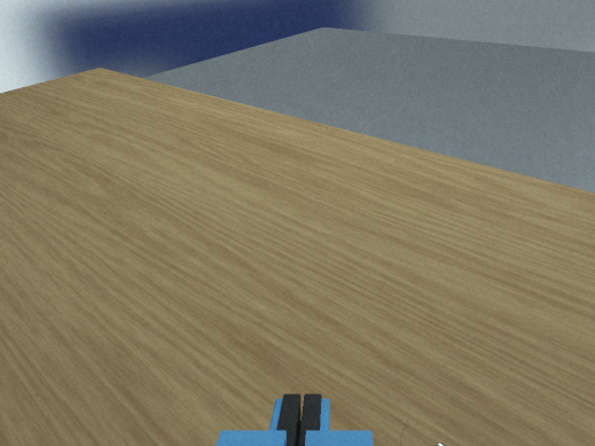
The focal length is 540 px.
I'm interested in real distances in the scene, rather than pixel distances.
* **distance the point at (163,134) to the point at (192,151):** 0.09 metres
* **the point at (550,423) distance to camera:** 0.26 metres
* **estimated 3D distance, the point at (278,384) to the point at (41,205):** 0.36 metres
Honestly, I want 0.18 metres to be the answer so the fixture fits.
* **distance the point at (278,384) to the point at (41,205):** 0.36 metres
